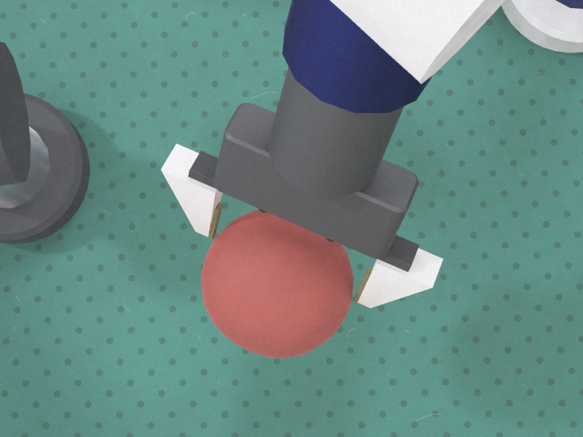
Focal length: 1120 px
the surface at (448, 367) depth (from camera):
74.9 cm
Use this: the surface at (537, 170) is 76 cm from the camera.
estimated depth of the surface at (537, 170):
76 cm
